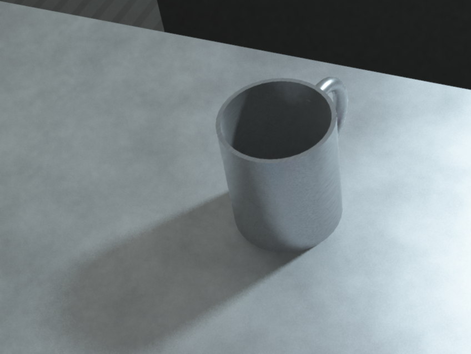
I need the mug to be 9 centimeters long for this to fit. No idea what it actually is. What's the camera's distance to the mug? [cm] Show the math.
Actual span ≈ 11.3 cm
Opposite edges: (281, 78), (281, 252)
Span in the image = 252 − 78 = 174 px
Focal length ≈ 880 px
Distance = focal length × actual span / span in the image = 880 × 11.3 / 174 = 57.1 cm
